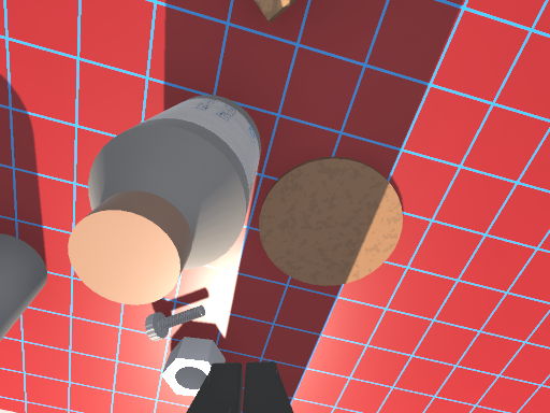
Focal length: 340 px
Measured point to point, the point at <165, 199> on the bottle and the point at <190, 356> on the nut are 188 millimetres apart.
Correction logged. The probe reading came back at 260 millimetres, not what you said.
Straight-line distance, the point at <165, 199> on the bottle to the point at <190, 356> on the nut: 260 millimetres.
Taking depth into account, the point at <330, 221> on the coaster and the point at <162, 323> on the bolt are 193 millimetres apart.
